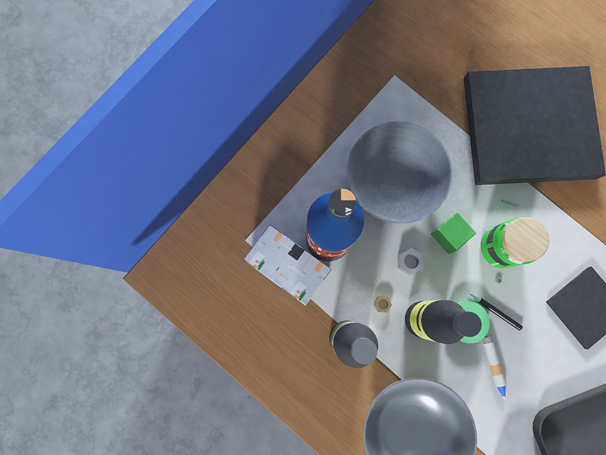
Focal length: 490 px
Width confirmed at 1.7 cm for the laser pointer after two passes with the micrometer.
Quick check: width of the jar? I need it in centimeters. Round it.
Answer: 7
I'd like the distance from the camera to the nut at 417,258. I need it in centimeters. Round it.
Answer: 82
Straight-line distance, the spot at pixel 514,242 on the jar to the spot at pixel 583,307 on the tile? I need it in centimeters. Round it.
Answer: 20
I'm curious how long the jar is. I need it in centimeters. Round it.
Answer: 11
